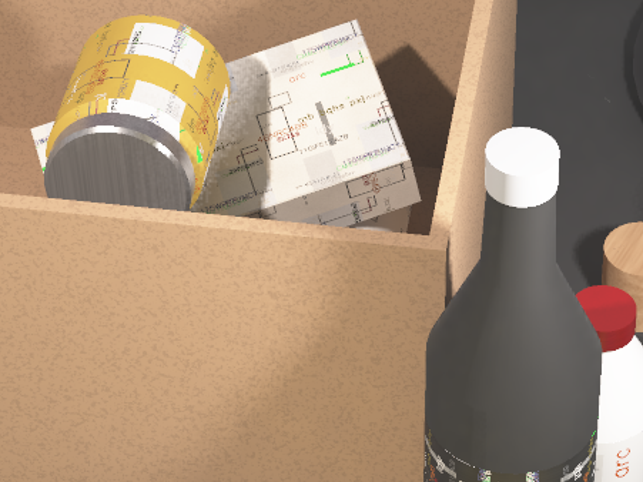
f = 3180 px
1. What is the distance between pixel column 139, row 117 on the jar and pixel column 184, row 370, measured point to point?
0.13 meters
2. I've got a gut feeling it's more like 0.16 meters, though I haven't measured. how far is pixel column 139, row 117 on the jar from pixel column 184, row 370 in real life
0.13 meters
